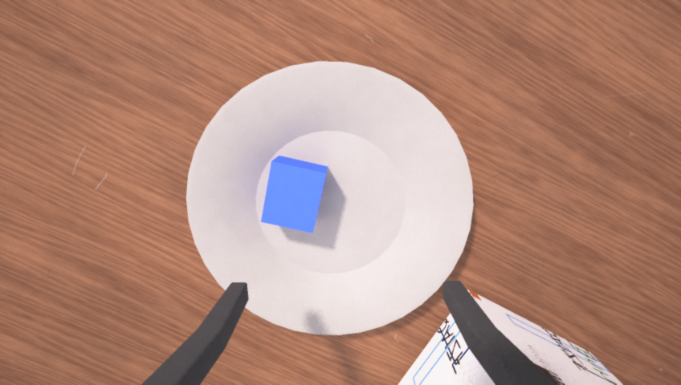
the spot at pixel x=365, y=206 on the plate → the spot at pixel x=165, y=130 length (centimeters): 12
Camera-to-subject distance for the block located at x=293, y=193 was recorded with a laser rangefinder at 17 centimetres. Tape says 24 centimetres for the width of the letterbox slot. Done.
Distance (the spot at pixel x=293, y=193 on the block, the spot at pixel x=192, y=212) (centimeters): 6
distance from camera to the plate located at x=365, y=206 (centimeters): 19
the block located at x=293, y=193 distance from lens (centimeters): 17
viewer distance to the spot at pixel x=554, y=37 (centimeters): 17
